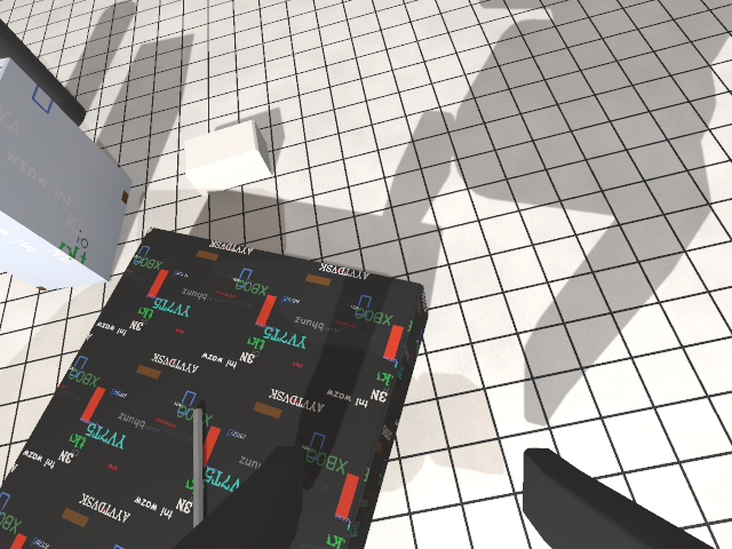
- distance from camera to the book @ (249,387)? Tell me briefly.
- 6.6 inches.
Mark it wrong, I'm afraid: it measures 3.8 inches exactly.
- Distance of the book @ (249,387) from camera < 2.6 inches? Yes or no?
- no
